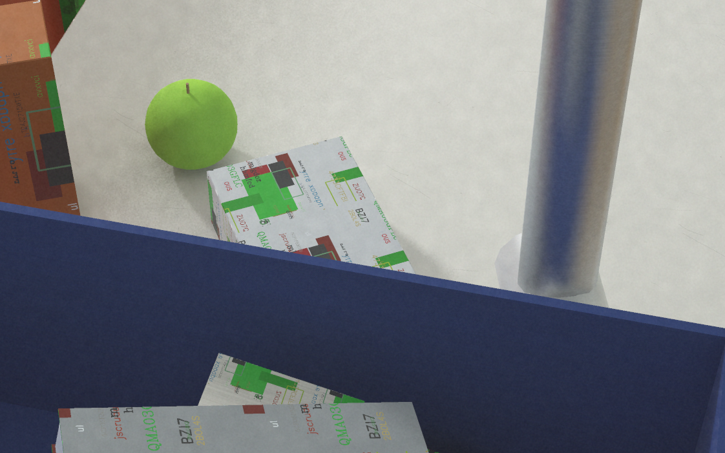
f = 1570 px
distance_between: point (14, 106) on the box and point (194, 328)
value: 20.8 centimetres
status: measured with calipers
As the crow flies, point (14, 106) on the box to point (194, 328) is 20.8 centimetres.
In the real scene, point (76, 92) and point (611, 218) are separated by 40.7 centimetres, point to point.
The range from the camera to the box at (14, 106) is 97.6 centimetres.
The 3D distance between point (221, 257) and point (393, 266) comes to 18.9 centimetres.
